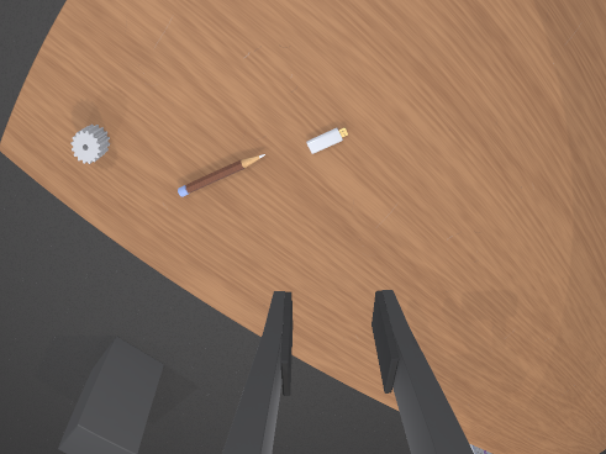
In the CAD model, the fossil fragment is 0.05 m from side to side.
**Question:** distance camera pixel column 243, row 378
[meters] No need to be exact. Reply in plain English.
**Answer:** Estimated at 1.72 m.

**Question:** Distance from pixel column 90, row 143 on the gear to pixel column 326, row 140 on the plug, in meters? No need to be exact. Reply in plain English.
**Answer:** Roughly 0.23 m in a straight line.

